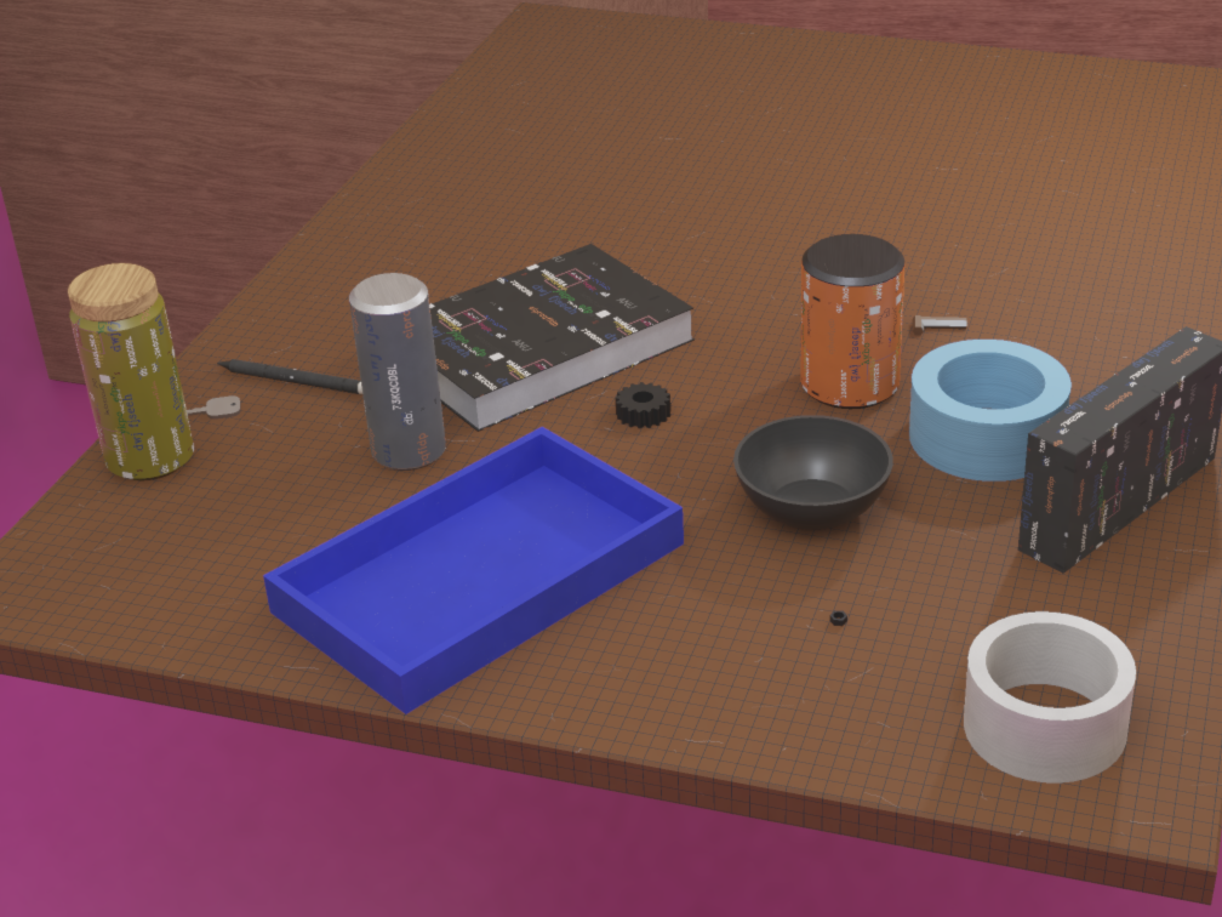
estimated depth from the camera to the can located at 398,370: 1.33 m
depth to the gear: 1.42 m
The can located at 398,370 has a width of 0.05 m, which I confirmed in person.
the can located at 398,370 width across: 0.05 m
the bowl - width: 0.1 m
